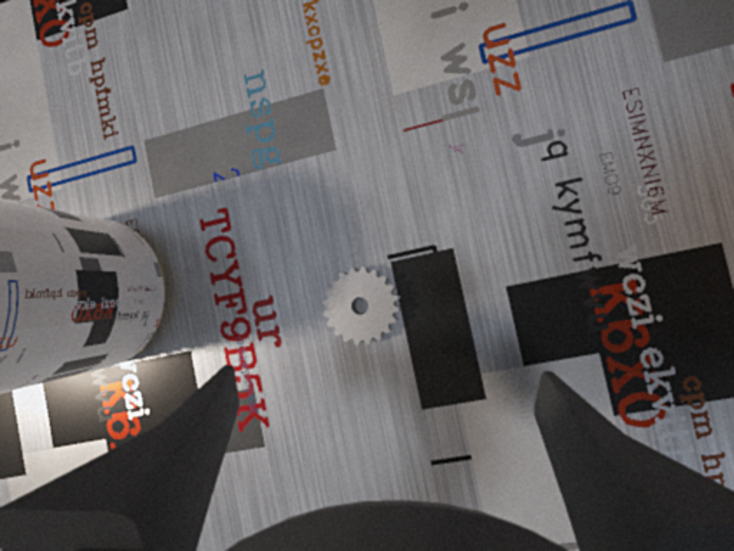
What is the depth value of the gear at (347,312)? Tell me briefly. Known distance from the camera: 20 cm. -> 20 cm.
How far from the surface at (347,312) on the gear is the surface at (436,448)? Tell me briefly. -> 7 cm
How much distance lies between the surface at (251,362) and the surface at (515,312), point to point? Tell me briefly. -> Straight line: 12 cm.
